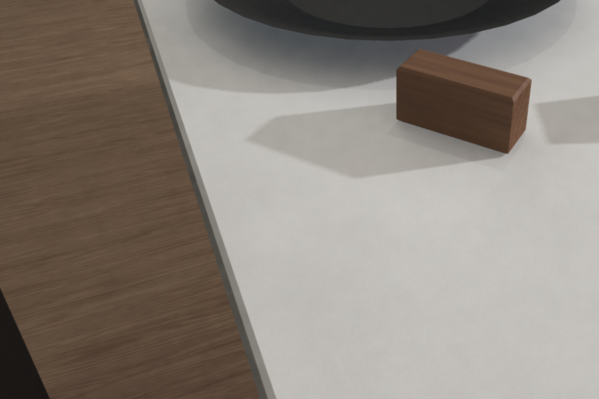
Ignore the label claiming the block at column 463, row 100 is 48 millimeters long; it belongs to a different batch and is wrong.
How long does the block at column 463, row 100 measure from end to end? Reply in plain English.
around 54 millimeters
